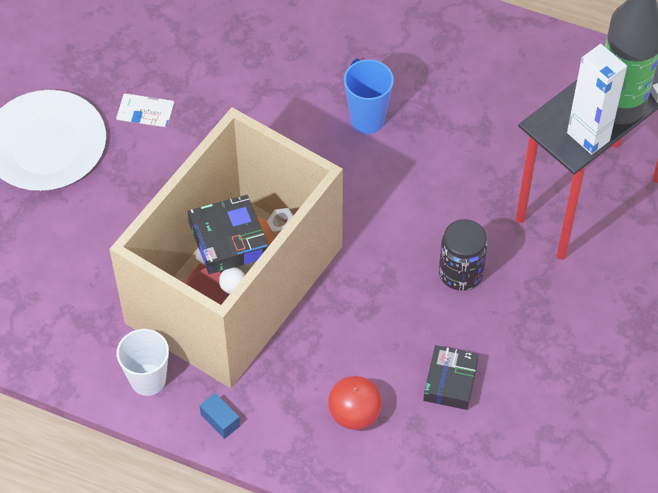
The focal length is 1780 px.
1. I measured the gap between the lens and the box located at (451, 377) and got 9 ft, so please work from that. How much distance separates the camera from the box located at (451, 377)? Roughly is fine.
9 ft
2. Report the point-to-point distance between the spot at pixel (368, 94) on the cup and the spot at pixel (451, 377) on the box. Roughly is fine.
2 ft
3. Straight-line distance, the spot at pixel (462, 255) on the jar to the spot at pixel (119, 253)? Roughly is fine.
2 ft
